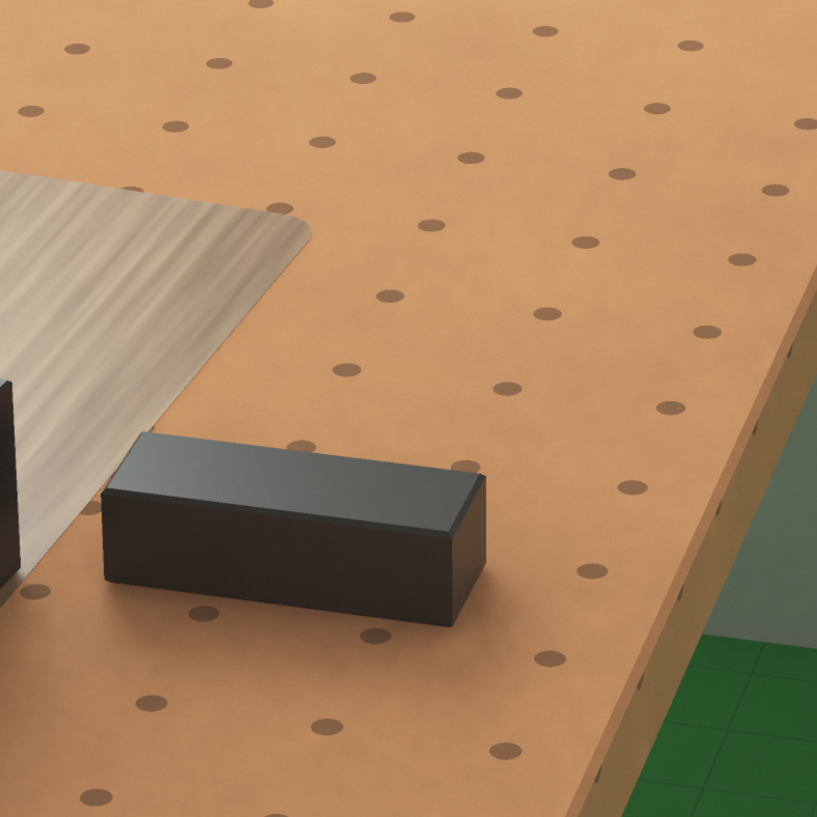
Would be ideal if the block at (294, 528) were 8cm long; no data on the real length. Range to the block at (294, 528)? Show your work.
Real size ≈ 8.9 cm
Opposite edges: (101, 505), (485, 552)
Size in pixels = sqrt((485 - 101)^2 + (552 - 505)^2) = 387 px
Focal length ≈ 5940 px
Depth = focal length * real size / size in pixels = 5940 * 8.9 / 387 = 136.6 cm
